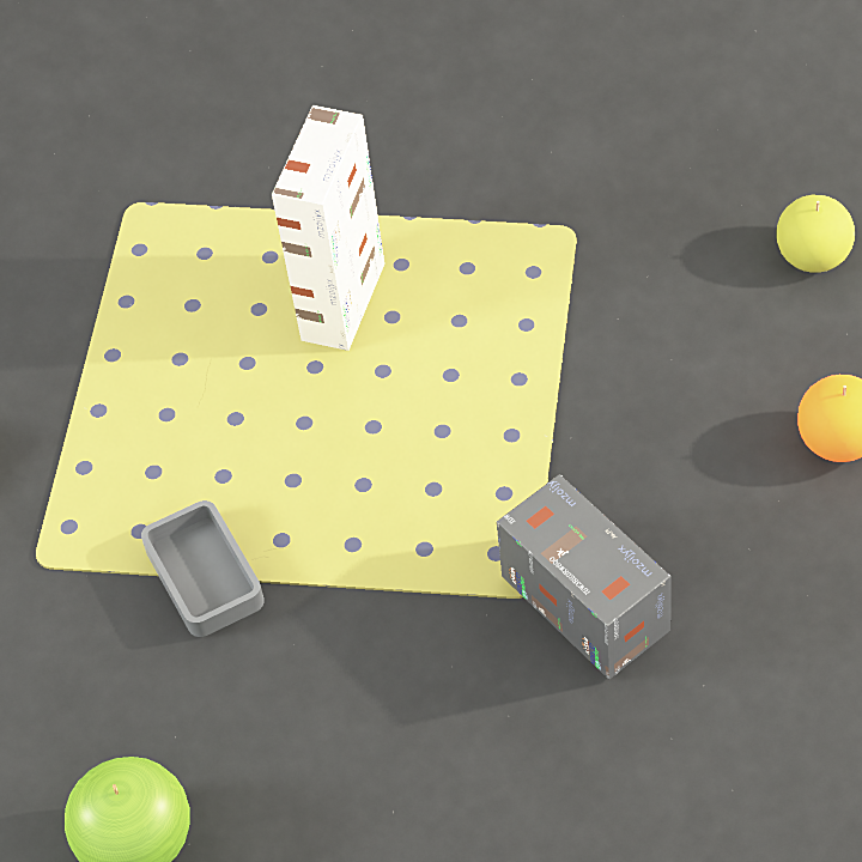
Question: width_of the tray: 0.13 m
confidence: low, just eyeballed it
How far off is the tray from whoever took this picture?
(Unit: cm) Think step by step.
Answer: Physical size: about 6.1 cm
Endpoints: (165, 588), (238, 548)
Size in the image = sqrt((238 - 165)^2 + (588 - 548)^2) = 83 px
Focal length: about 2420 px
Depth = focal length * physical size / size in the image = 2420 * 6.1 / 83 = 177.9 cm
